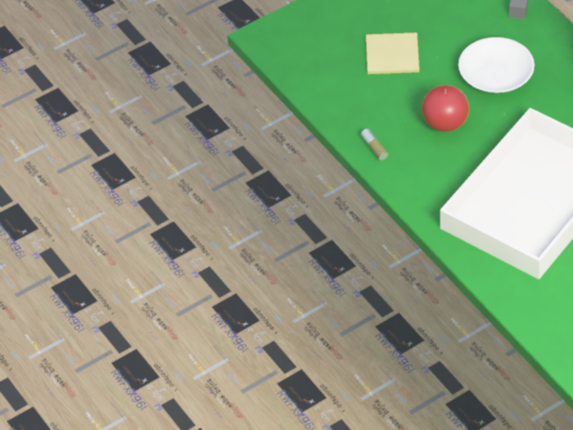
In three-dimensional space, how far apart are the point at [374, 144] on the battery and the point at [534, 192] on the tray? I'd say 1 foot.
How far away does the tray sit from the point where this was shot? 14 feet.
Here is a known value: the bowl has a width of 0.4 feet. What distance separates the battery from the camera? 13.1 feet from the camera.
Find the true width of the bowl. It's 0.4 feet.
